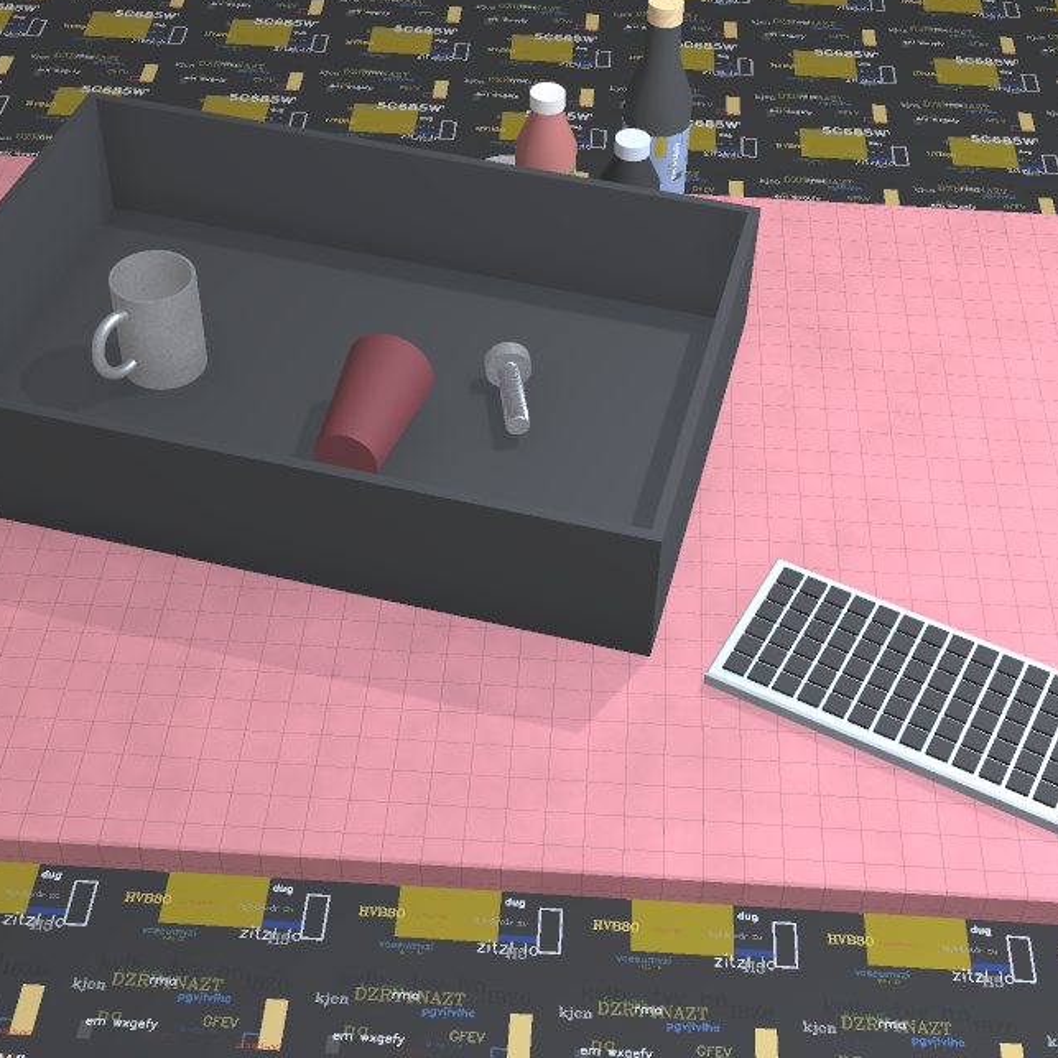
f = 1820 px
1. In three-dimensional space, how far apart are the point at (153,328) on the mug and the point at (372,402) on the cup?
20 cm
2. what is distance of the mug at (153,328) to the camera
145 cm
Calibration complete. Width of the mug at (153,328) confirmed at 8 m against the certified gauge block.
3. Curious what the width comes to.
I think there's been a mix-up: it looks like 8 cm, not 8 m.
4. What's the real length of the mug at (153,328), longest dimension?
11 cm
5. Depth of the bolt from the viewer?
148 cm
